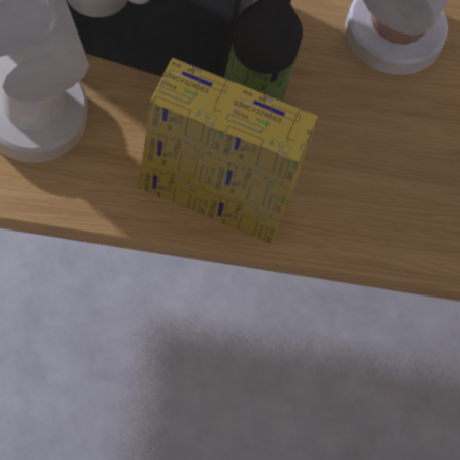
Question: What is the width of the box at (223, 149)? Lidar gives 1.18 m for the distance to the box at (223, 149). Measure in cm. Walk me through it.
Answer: Depth: about 118.0 cm (your figure)
Edges: (147, 121), (296, 180)
Size in pixels = sqrt((296 - 147)^2 + (180 - 121)^2) = 160 px
Focal length: about 1350 px
Physical size = depth * size in pixels / focal length = 118.0 * 160 / 1350 = 14.0 cm
